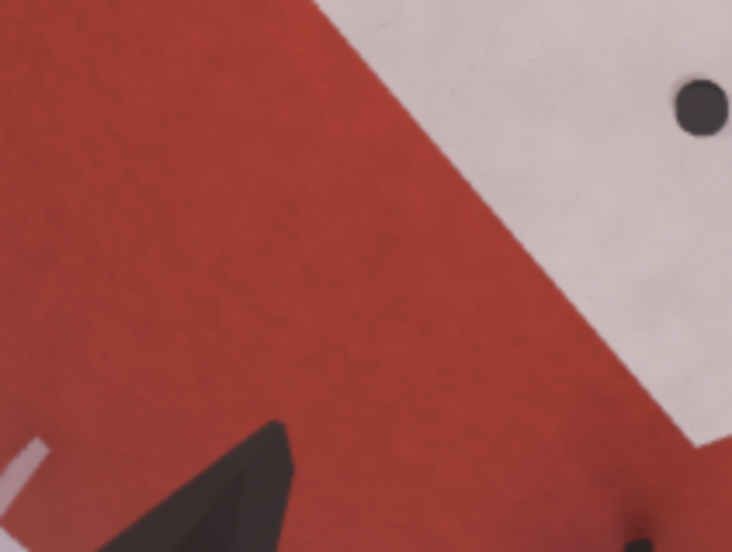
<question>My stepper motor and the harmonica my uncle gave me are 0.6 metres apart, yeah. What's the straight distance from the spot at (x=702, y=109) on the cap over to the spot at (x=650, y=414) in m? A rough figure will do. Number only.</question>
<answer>1.22</answer>
